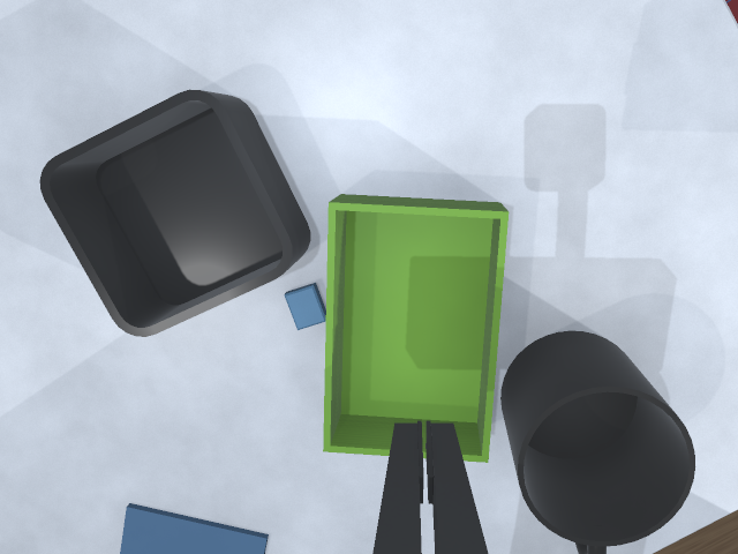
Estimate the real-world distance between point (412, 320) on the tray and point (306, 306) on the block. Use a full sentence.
The Euclidean distance from point (412, 320) on the tray to point (306, 306) on the block measures 6.6 cm.
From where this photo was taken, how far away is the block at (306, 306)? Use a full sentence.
The z-distance from the camera to the block at (306, 306) is 40.6 cm.
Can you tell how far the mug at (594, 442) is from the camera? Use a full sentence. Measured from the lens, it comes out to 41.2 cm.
The camera is separated from the mug at (594, 442) by 41.2 cm.
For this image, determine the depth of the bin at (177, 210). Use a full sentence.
The camera sees the bin at (177, 210) at a depth of 40.8 cm.
